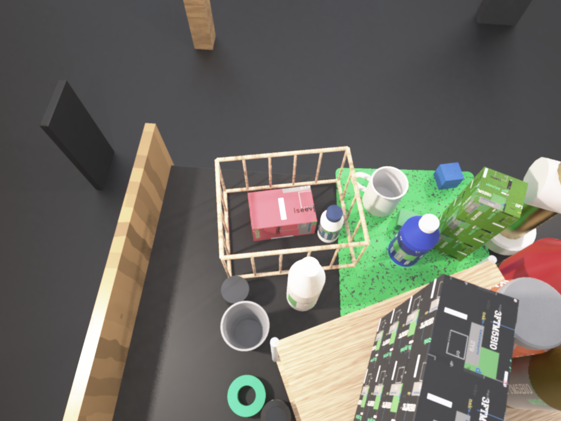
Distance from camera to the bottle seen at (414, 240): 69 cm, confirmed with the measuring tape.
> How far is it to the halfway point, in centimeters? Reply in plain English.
That comes to 34.5 cm.
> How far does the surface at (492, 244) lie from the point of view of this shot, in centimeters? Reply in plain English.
It's 78.5 cm away.
